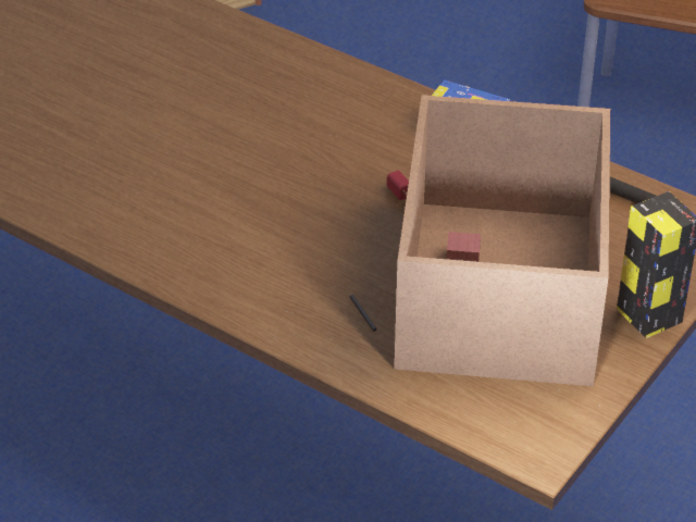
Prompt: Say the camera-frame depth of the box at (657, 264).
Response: 2.64 meters

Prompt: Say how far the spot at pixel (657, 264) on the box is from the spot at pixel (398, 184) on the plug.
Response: 0.52 meters

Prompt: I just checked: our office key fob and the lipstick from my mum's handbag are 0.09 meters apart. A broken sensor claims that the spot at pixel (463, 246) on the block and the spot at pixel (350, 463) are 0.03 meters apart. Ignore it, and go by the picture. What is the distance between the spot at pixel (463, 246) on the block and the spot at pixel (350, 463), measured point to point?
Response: 0.92 meters

